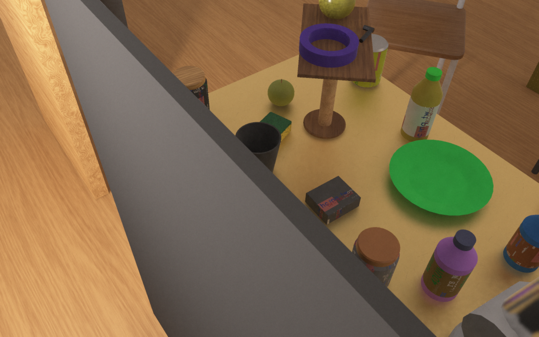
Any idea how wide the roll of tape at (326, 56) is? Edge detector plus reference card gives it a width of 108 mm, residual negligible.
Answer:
108 mm
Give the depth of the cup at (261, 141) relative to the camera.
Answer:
1014 mm
